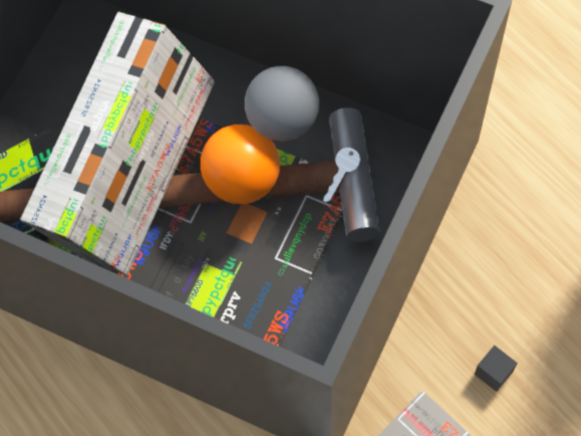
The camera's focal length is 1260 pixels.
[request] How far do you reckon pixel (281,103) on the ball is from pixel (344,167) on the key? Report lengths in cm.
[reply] Around 10.2 cm.
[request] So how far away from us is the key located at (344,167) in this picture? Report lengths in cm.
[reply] Around 101 cm.
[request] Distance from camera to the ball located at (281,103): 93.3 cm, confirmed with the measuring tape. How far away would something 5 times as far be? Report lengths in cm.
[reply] 466.5 cm.
